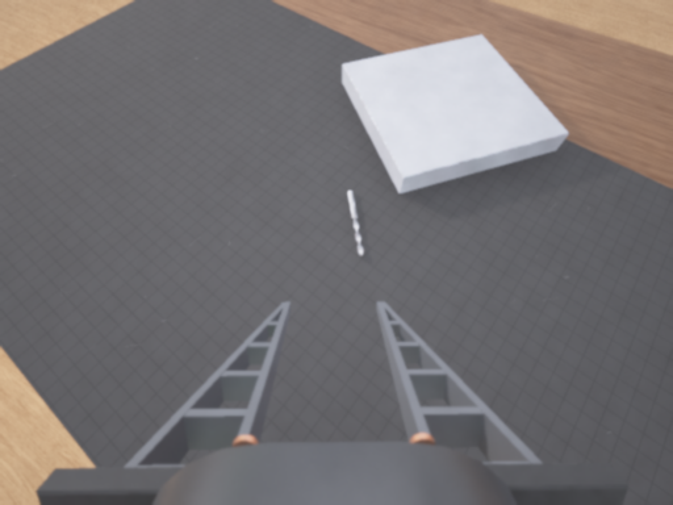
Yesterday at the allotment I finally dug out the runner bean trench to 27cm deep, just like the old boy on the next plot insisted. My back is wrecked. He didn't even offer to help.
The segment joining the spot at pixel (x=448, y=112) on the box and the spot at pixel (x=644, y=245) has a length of 18.9cm.
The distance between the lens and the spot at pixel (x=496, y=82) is 32.5cm.
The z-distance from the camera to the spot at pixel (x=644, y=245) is 26.8cm.
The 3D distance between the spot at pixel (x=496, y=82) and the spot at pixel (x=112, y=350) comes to 39.1cm.
